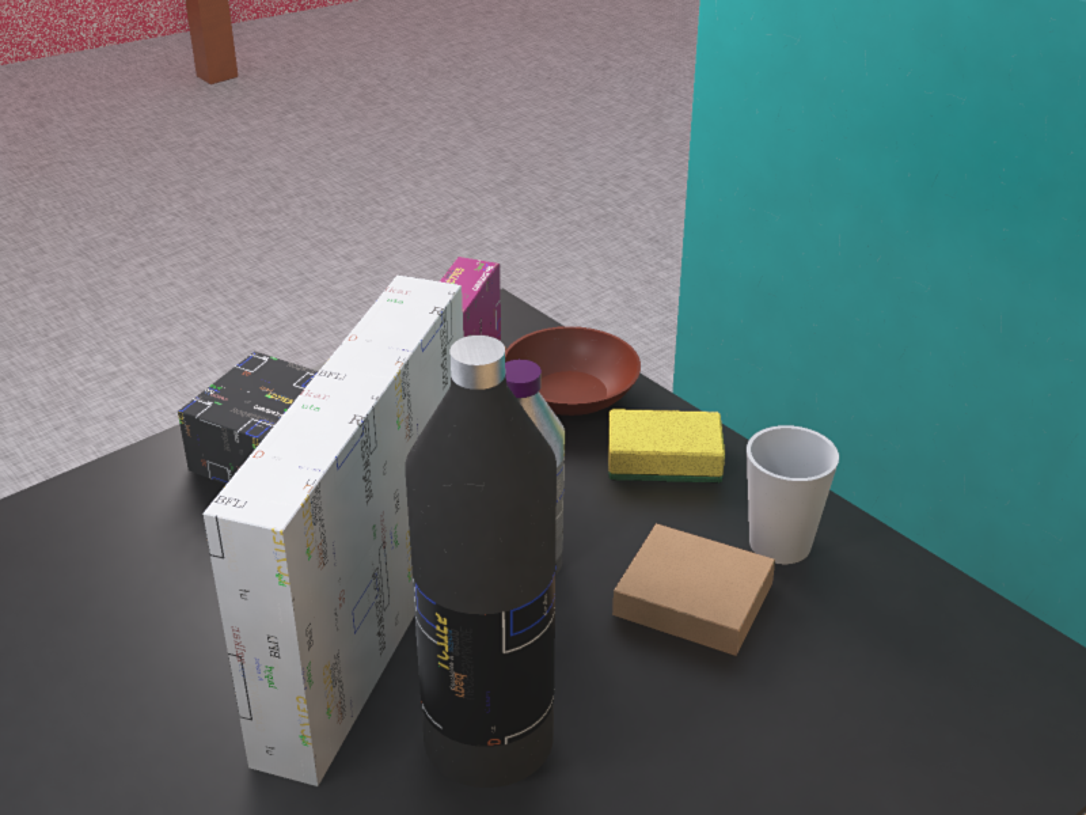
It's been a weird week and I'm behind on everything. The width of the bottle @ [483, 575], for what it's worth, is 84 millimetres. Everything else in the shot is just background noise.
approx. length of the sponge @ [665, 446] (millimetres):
95
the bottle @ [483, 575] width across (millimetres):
84
